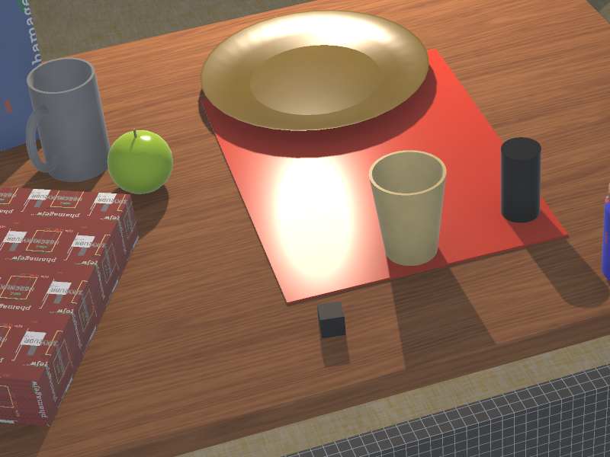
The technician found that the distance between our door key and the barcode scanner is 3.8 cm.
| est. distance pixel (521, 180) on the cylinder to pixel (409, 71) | 30 cm. |
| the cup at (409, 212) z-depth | 138 cm. |
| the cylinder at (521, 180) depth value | 144 cm. |
